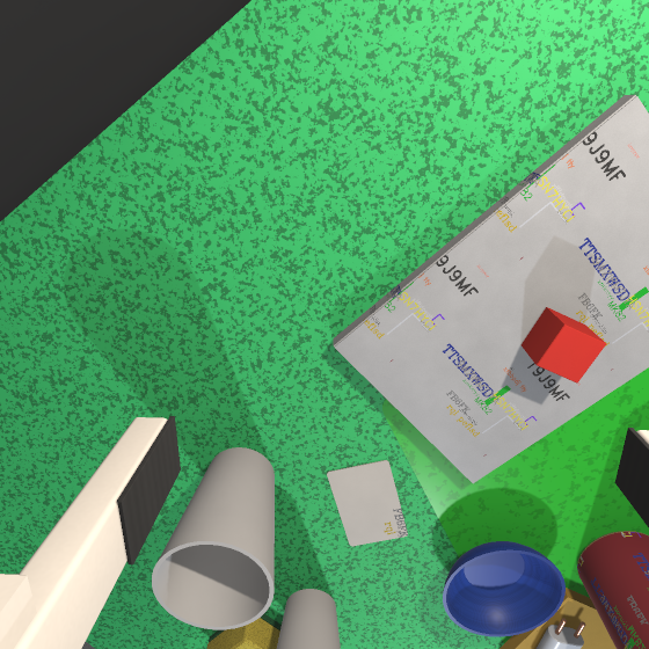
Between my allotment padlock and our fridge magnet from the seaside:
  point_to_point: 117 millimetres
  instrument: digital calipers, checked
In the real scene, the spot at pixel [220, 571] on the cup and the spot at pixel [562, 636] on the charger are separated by 338 millimetres, point to point.
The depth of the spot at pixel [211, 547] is 405 millimetres.
